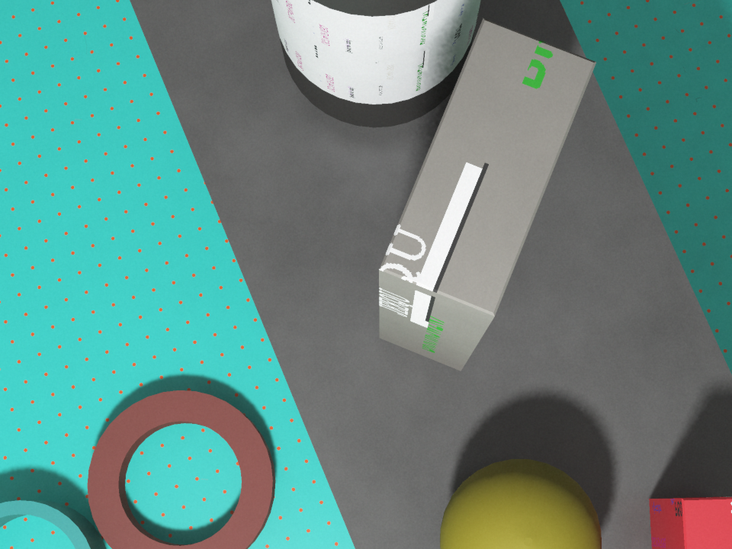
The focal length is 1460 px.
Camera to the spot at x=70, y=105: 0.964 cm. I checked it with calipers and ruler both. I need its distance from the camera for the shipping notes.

I think there's been a mix-up: it looks like 0.964 m, not 0.964 cm.

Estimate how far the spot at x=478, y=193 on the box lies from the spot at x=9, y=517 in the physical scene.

Around 0.532 m, point to point.

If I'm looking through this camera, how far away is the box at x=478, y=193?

0.463 m from the camera.

